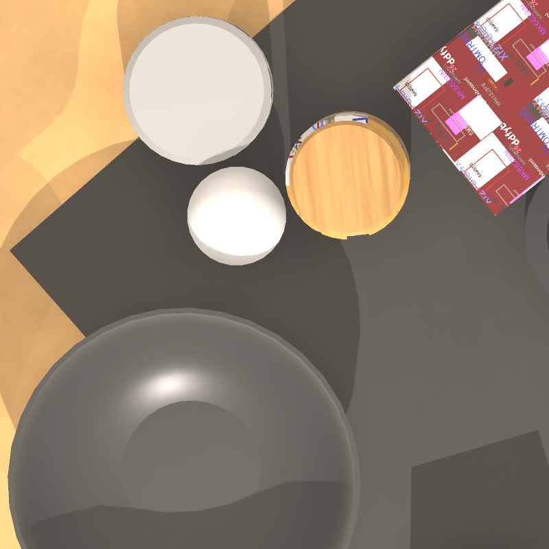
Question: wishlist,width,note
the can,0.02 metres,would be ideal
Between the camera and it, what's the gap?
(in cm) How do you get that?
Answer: True span ≈ 8.5 cm
Endpoints: (131, 123), (264, 56)
Span in the image = √((264 − 131)² + (123 − 56)²) = 149 px
Focal length ≈ 3930 px
Distance from the camera = focal length × true span ÷ span in the image = 3930 × 8.5 ÷ 149 = 224.2 cm
